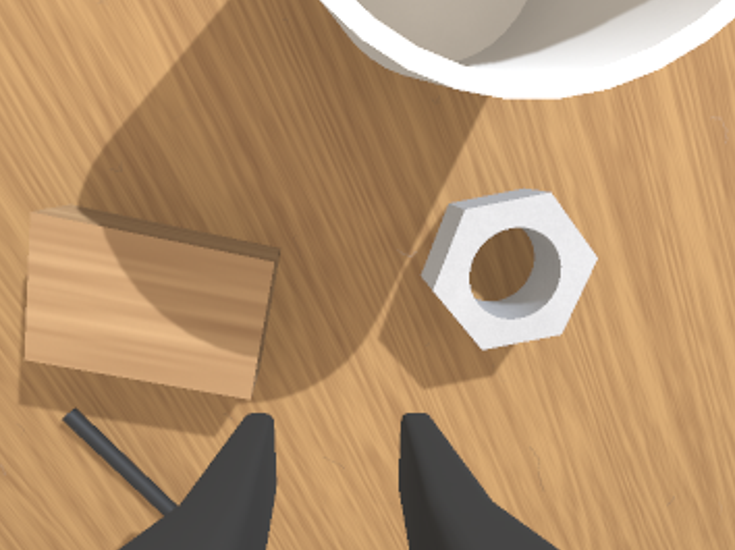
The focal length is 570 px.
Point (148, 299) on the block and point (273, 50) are 0.073 meters apart.
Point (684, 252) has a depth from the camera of 0.177 meters.
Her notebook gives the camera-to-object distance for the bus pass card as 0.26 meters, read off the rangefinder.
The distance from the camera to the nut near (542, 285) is 0.164 meters.
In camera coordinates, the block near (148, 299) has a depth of 0.145 meters.
